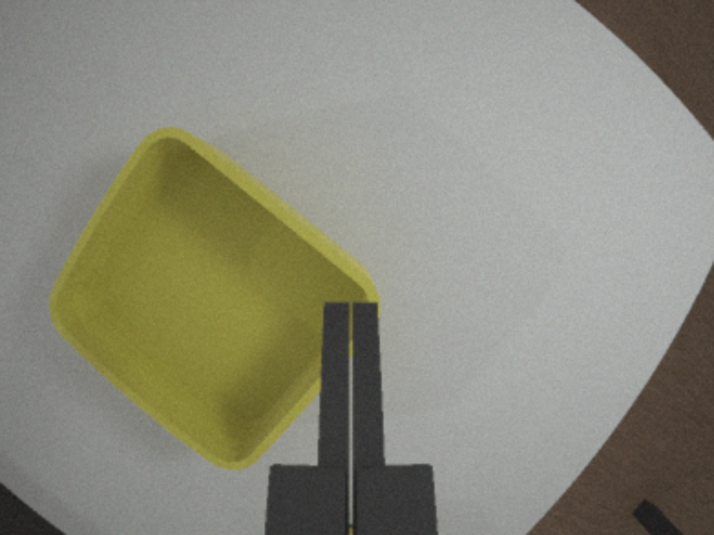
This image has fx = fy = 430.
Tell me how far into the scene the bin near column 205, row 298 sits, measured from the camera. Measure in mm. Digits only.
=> 325
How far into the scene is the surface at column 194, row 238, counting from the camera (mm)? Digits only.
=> 319
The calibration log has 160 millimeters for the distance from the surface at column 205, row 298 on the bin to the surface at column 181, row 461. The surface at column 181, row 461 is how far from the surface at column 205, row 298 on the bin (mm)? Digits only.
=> 160
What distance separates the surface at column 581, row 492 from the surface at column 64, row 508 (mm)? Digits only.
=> 1661
